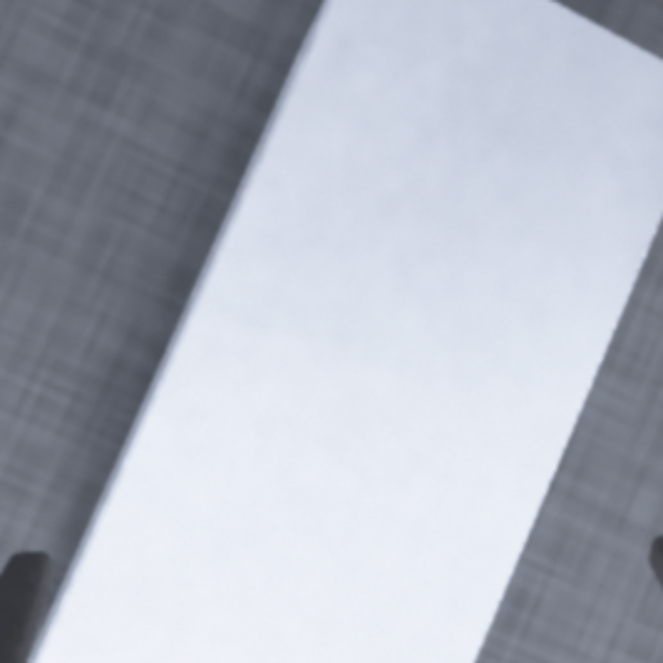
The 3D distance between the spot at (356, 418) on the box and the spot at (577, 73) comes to 7 cm.
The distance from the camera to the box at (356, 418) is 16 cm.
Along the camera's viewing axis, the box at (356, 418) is 16 cm out.
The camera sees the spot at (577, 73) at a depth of 17 cm.
